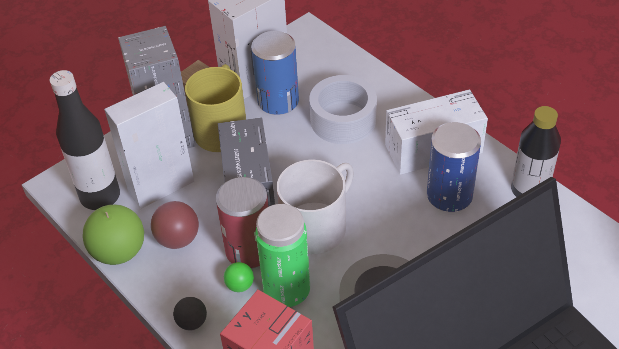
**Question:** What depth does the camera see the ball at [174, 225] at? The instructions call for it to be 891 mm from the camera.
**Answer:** About 1224 mm

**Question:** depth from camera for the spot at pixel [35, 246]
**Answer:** About 2370 mm

